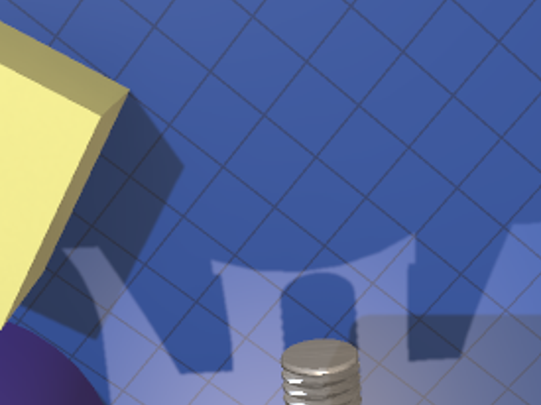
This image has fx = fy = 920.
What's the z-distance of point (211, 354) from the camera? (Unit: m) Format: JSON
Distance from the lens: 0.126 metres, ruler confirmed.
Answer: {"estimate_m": 0.126}
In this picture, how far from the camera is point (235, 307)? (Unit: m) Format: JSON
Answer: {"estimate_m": 0.124}
